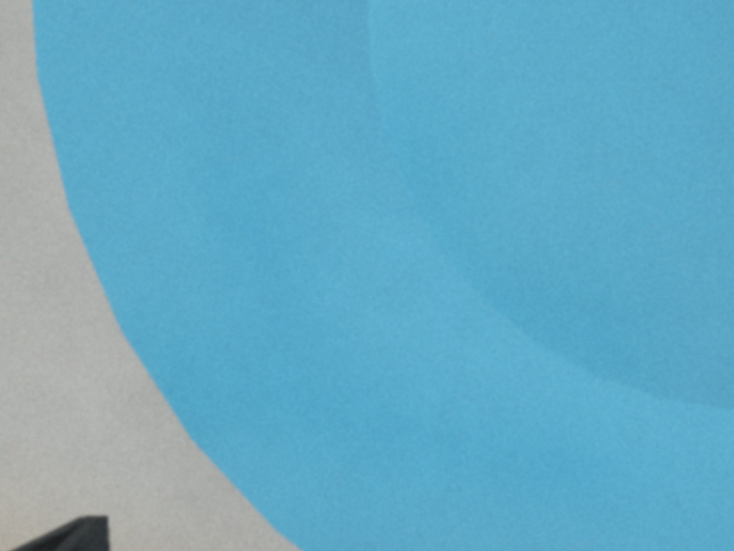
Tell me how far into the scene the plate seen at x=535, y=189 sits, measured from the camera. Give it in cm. Estimated at 12.7 cm.
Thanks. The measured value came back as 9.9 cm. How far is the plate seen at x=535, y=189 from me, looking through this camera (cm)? That's 9.9 cm.
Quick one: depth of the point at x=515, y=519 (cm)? The camera is 10.1 cm from the point at x=515, y=519.
